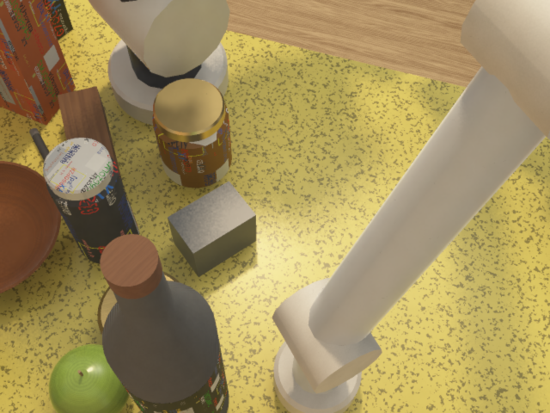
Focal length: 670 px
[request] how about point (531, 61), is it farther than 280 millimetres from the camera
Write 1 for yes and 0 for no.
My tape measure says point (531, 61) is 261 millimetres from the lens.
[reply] 0.
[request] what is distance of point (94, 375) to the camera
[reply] Approximately 508 millimetres.
